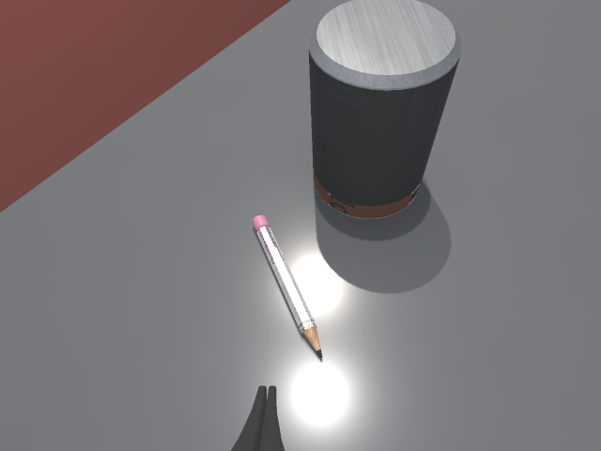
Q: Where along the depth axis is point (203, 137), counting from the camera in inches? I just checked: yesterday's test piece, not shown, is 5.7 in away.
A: Looks like 12.5 in.
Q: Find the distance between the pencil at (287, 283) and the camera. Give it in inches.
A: Estimated at 9.3 in.
